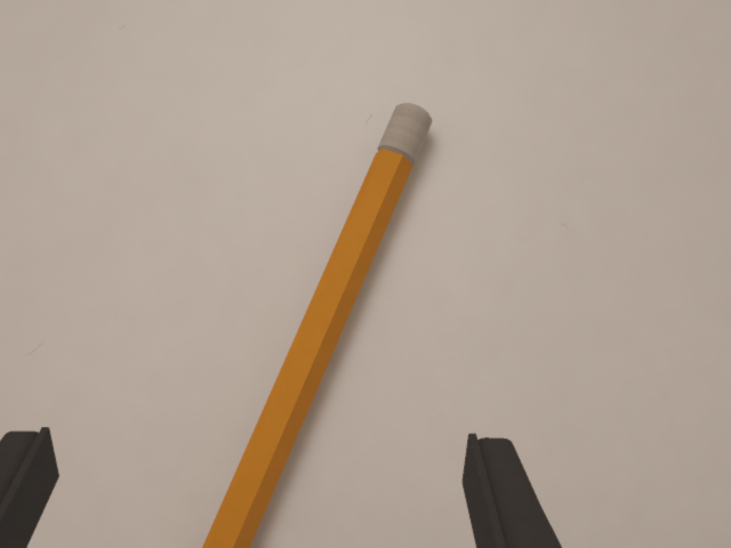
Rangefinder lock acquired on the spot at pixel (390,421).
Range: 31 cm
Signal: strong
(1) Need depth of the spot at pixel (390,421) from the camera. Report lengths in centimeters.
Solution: The stated value is 31 cm.
